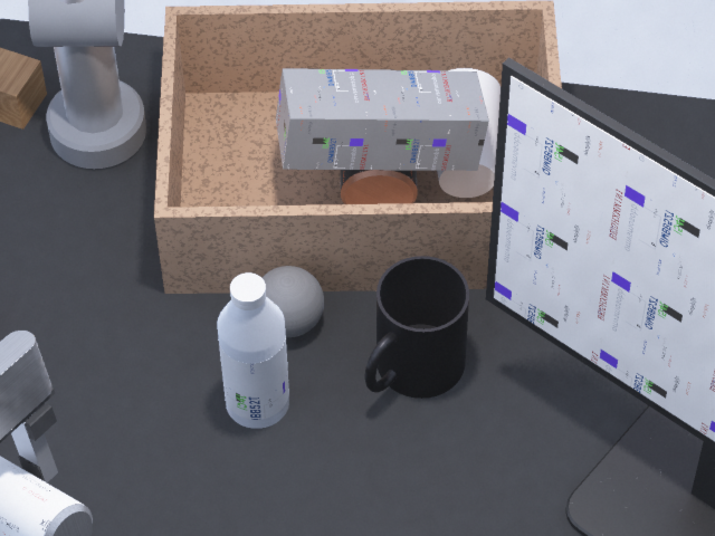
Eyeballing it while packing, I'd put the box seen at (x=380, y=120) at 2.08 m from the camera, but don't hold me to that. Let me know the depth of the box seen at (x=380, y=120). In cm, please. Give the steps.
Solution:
Actual size ≈ 19.8 cm
Endpoints: (276, 118), (488, 120)
Size in pixels = sqrt((488 - 276)^2 + (120 - 118)^2) = 212 px
Focal length ≈ 2110 px
Distance from the camera = focal length * actual size / size in pixels = 2110 * 19.8 / 212 = 197.1 cm
